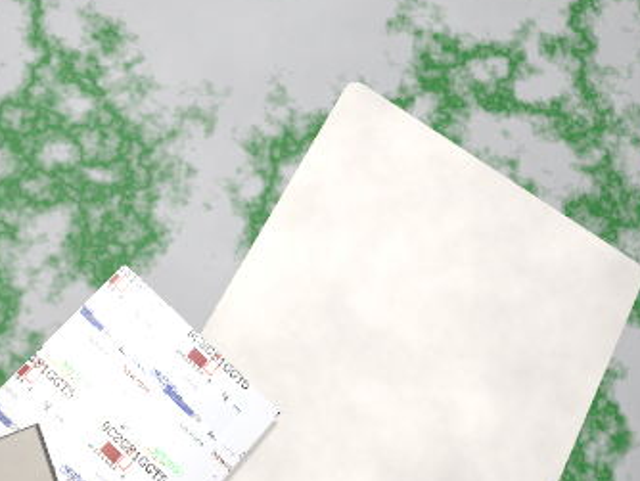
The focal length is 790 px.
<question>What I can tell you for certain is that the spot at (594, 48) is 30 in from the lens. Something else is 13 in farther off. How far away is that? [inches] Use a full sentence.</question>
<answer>That comes to 43 in.</answer>
